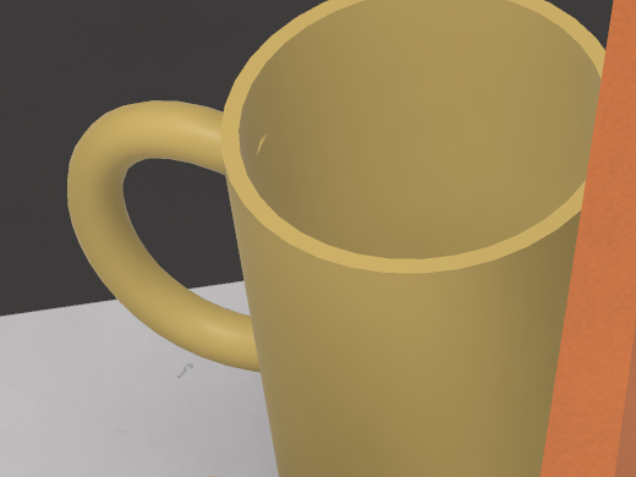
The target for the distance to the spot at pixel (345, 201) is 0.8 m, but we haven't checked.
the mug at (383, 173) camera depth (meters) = 0.643
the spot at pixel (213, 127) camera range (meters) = 0.611
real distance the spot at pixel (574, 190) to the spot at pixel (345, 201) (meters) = 0.041
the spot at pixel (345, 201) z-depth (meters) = 0.643
